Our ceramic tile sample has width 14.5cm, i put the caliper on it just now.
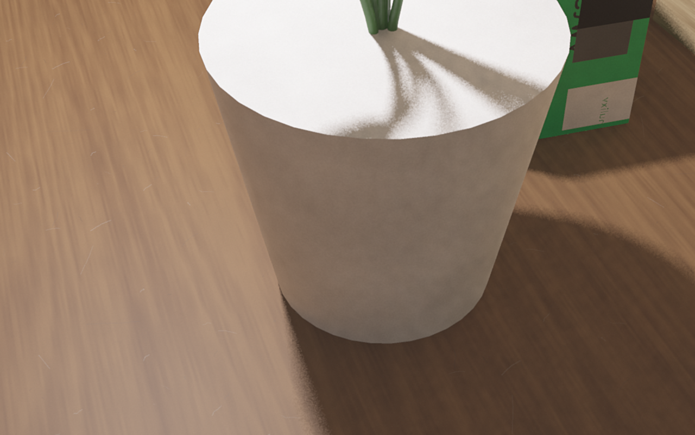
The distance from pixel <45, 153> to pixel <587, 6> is 29.1cm.
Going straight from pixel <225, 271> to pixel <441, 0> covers 16.3cm.
